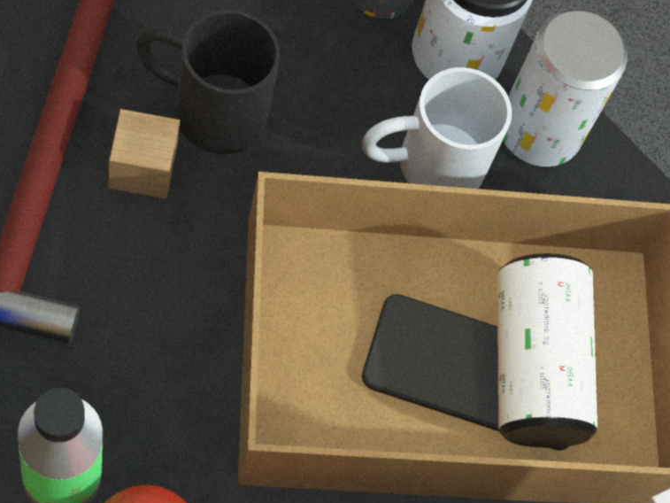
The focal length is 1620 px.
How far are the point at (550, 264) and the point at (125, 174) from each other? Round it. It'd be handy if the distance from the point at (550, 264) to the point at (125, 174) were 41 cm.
About 31 cm apart.
